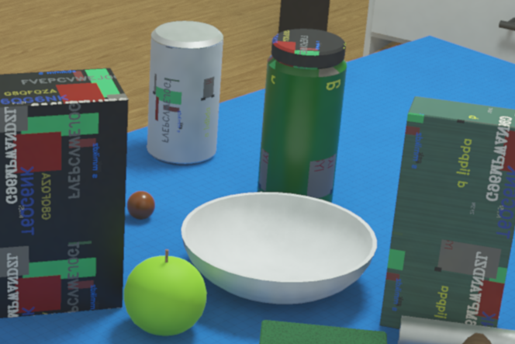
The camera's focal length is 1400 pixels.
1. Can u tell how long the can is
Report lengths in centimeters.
13.3 centimeters
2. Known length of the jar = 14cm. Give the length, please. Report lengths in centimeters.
14 centimeters
